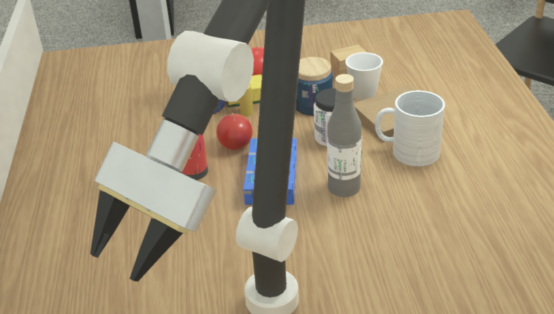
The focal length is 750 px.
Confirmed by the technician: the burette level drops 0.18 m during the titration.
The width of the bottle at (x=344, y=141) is 0.06 m.
